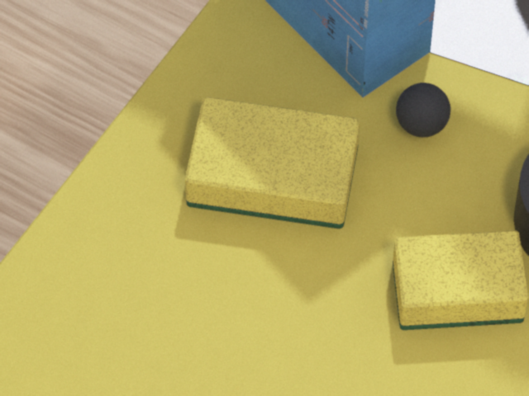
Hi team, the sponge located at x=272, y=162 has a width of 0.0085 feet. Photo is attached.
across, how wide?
Roughly 0.3 feet. The 0.0085 feet figure must have the wrong number or unit.

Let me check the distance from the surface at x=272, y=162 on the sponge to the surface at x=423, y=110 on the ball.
0.4 feet

